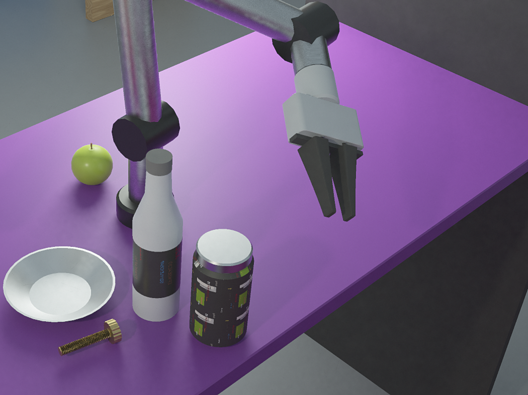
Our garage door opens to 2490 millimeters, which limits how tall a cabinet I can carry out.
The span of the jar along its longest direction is 146 millimeters.
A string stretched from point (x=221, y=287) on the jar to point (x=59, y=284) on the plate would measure 248 millimeters.
